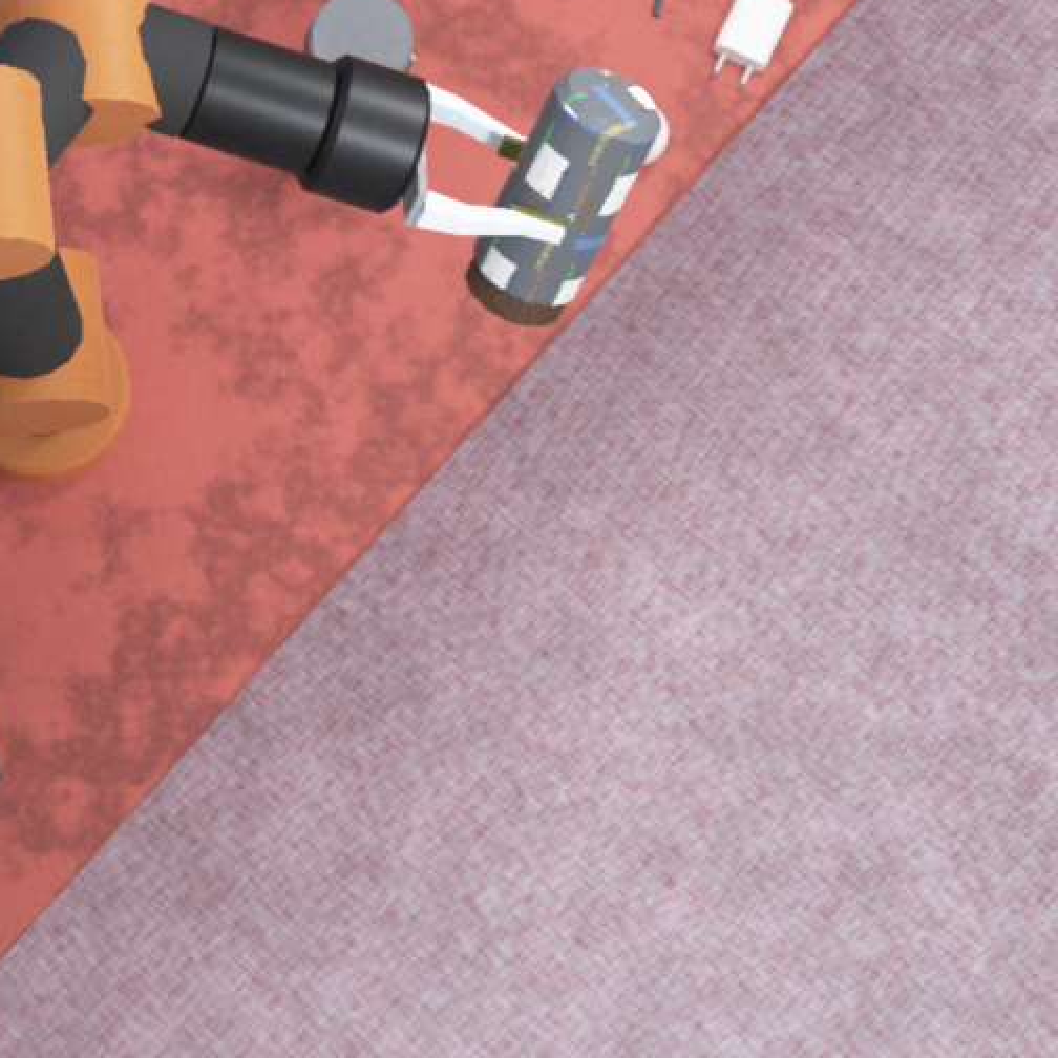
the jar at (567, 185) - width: 0.06 m
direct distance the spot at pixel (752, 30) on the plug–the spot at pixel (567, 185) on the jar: 0.46 m
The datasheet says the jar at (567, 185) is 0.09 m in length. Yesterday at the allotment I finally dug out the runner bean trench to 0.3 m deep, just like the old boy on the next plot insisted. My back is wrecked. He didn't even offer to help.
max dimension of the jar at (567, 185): 0.09 m
